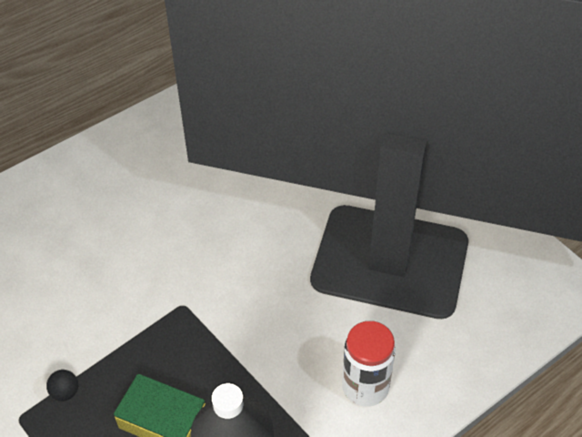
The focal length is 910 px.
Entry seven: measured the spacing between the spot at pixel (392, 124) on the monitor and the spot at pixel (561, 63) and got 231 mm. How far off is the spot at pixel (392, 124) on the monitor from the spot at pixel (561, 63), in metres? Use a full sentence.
A straight line from the spot at pixel (392, 124) on the monitor to the spot at pixel (561, 63) would be 0.231 meters long.
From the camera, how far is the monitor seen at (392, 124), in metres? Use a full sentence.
The camera is separated from the monitor seen at (392, 124) by 1.163 meters.
